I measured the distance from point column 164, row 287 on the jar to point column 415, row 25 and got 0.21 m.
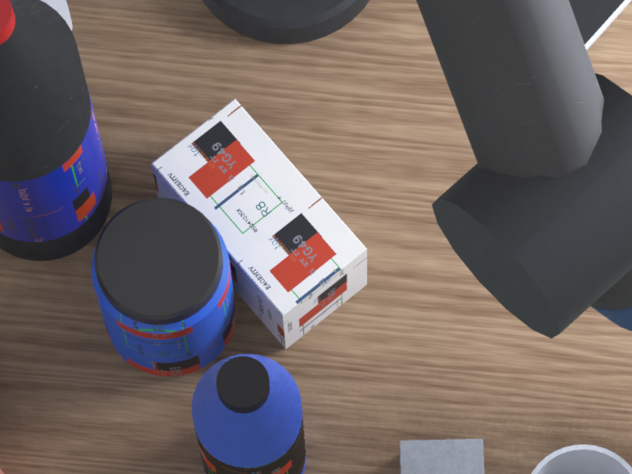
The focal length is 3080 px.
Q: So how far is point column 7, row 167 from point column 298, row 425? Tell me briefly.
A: I get 0.16 m.
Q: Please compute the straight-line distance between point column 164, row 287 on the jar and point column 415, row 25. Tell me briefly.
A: That's given as 0.21 m.
